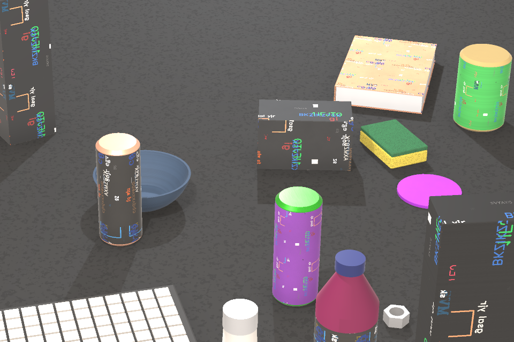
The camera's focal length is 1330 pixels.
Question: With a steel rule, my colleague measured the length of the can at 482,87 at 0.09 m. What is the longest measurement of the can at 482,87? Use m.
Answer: It's 0.09 m, as stated.

